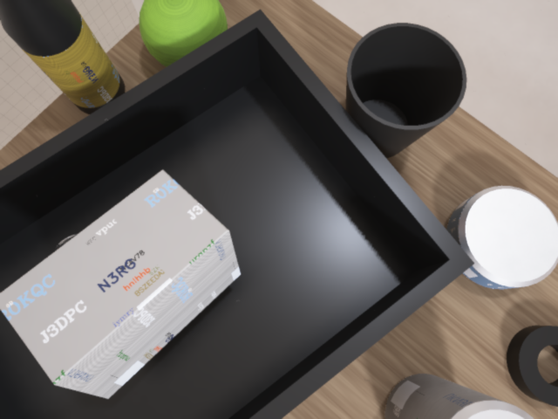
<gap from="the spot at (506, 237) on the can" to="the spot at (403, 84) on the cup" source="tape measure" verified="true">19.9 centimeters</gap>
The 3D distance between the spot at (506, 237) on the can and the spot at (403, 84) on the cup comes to 19.9 centimeters.
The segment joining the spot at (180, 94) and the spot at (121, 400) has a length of 32.2 centimeters.
